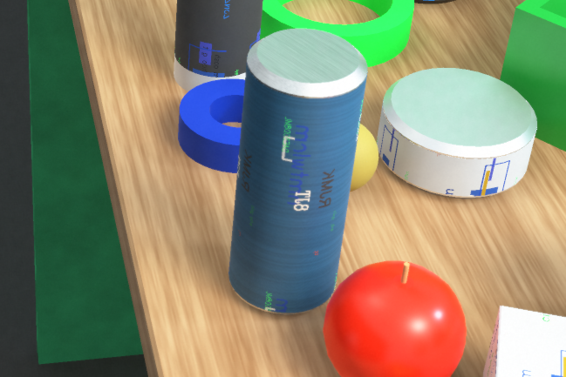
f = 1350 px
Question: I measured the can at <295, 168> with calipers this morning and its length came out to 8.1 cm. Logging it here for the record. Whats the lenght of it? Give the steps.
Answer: True span = 8.1 cm (your figure)
Answer: 8.1 cm
